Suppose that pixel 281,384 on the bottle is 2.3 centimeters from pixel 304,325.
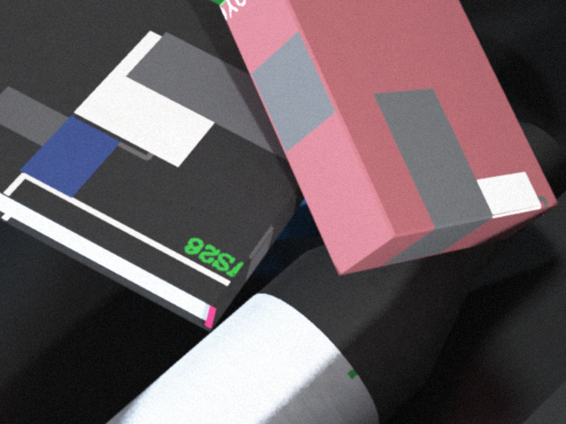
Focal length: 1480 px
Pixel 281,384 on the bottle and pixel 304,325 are 2.3 centimeters apart.
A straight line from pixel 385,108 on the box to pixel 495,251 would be 10.2 centimeters long.
